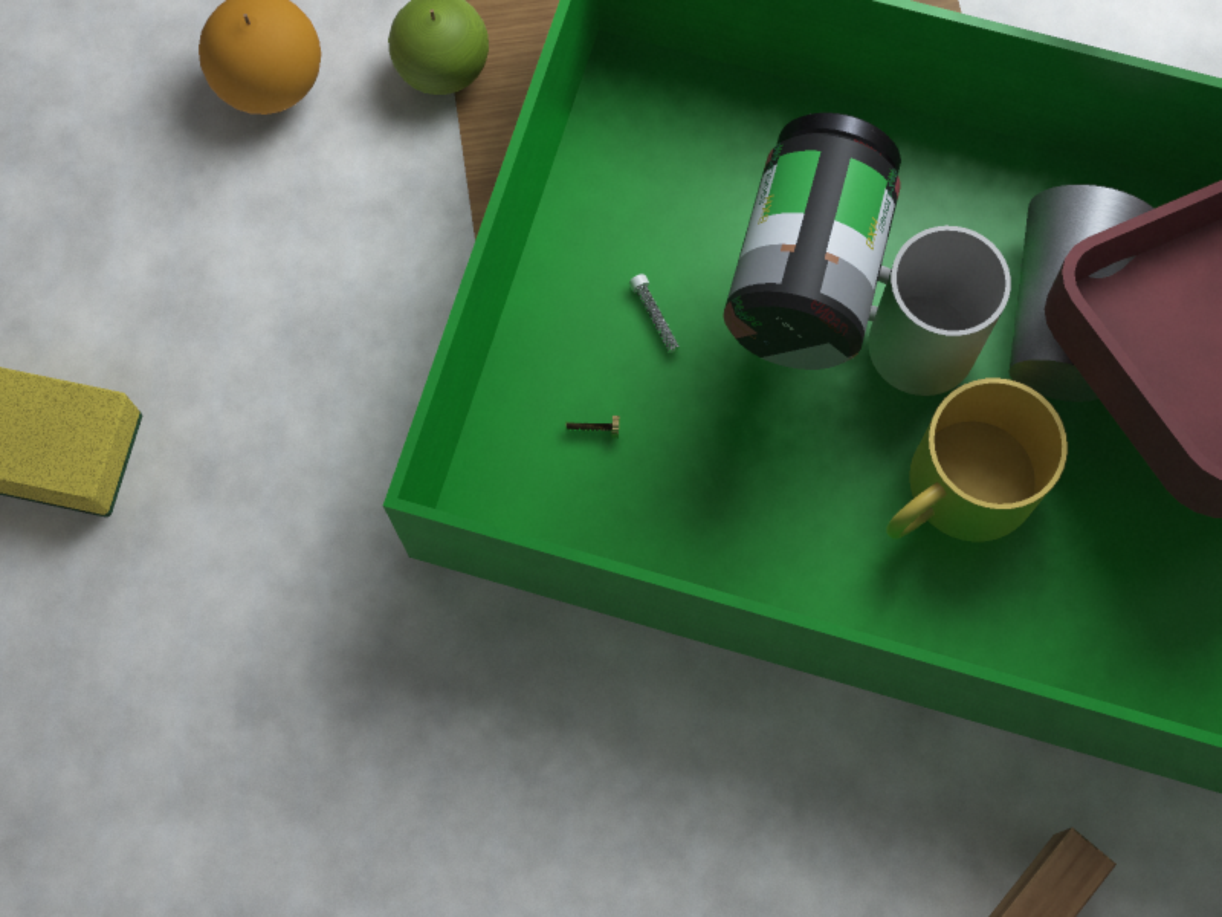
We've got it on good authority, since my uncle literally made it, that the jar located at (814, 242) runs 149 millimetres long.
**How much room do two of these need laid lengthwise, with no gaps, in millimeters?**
It works out to 298 millimetres.

